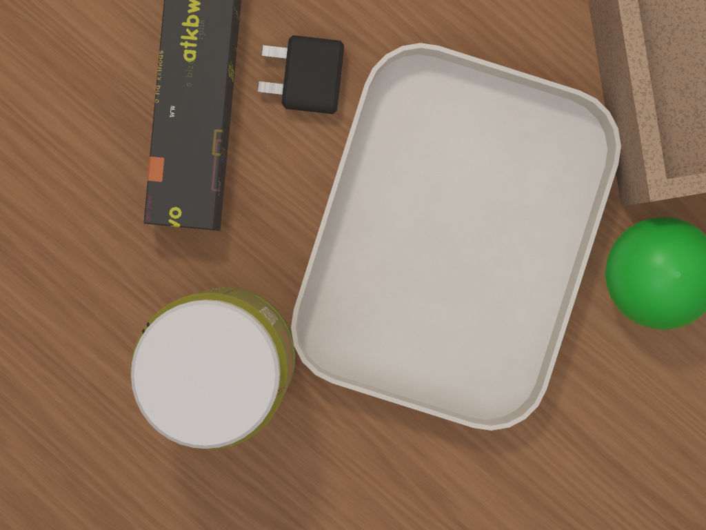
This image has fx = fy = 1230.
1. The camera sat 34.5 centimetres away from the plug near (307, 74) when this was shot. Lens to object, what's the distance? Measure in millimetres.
345
